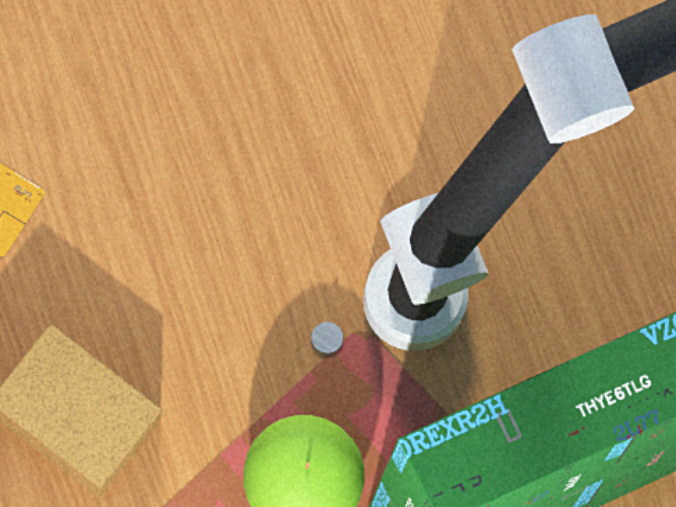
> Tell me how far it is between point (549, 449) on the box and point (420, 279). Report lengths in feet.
0.6 feet
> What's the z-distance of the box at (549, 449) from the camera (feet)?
9.9 feet
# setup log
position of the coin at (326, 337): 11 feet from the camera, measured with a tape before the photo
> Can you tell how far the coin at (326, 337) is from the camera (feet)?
11 feet
